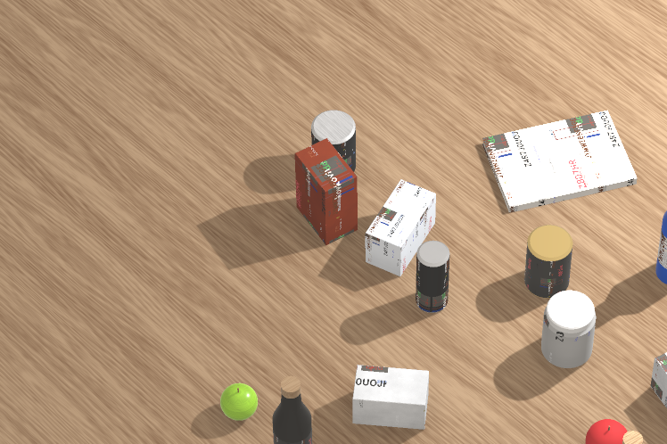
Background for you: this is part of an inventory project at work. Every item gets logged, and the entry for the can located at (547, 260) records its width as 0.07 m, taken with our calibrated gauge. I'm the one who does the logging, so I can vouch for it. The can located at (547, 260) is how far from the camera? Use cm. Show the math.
Actual size = 7.0 cm (given)
Edges: (526, 259), (570, 263)
Apparent size = sqrt((570 - 526)^2 + (263 - 259)^2) = 44 px
Focal length: about 2800 px
Distance from the camera = focal length * actual size / apparent size = 2800 * 7.0 / 44 = 445.5 cm
